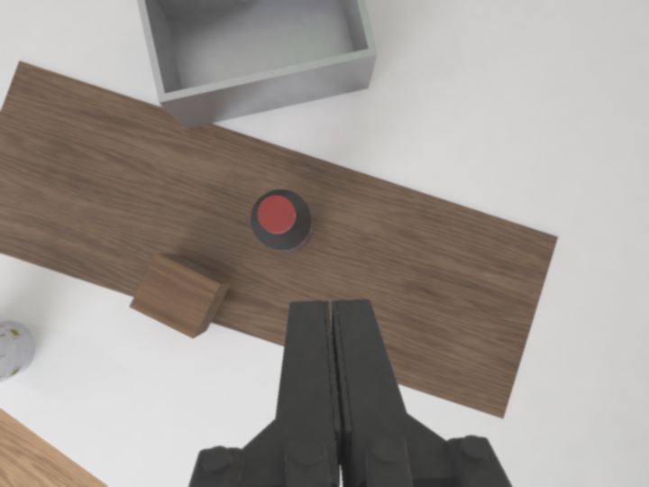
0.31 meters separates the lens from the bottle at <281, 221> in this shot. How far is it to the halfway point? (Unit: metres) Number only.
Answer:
0.155
